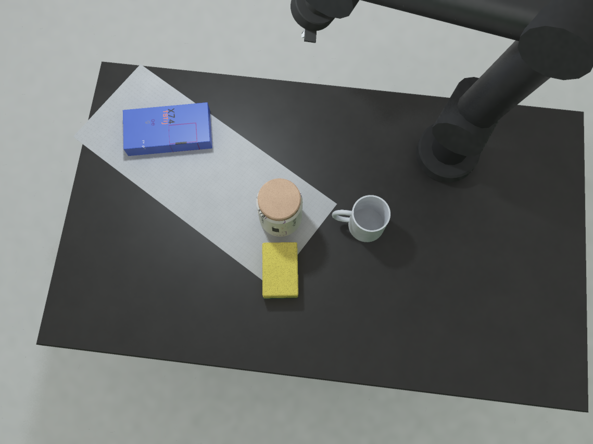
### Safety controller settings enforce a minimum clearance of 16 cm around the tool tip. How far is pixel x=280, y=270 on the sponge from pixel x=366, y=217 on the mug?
about 21.3 cm

